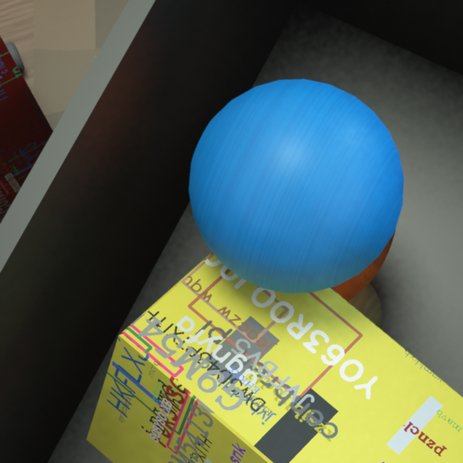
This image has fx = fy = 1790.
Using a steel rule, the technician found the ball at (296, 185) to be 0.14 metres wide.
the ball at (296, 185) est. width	0.14 metres.
